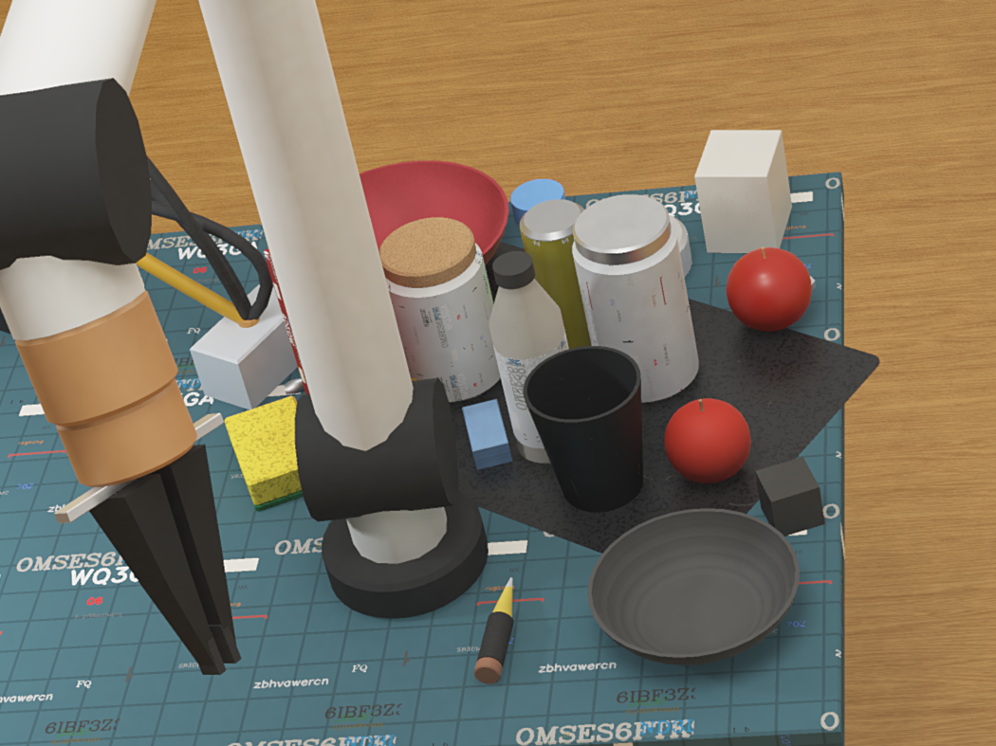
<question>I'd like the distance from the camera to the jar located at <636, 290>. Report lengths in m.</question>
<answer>About 1.96m</answer>
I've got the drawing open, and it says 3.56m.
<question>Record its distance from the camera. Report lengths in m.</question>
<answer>3.56m</answer>
